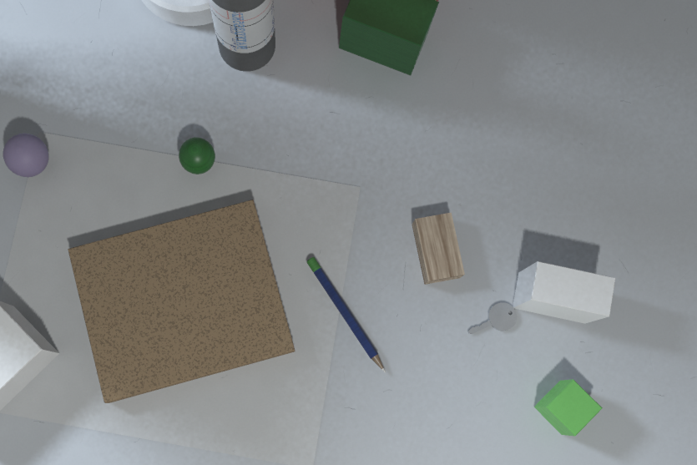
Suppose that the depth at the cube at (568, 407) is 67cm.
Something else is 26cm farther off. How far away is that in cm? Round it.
93
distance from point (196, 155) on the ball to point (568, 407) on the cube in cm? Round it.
42
